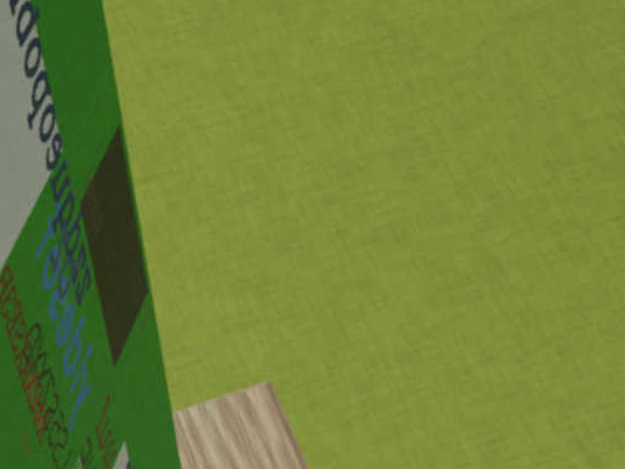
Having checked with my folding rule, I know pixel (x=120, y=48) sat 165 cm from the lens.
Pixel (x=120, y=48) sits 165 cm from the camera.
